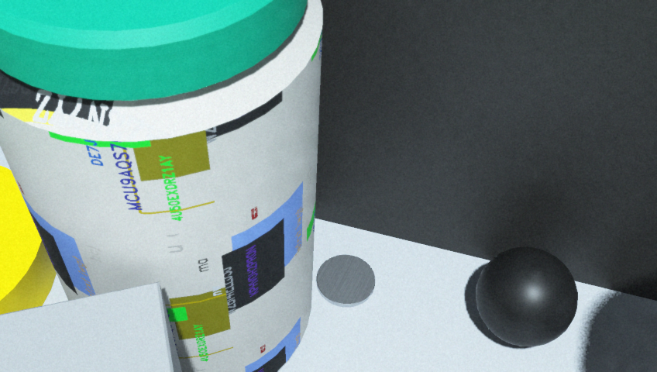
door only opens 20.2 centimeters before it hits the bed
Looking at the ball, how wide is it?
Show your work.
Depth: about 22.4 cm
Edge pixels: (476, 296), (577, 296)
Apparent size = 577 - 476 = 101 px
Focal length: about 750 px
True size = depth * apparent size / focal length = 22.4 * 101 / 750 = 3.0 cm
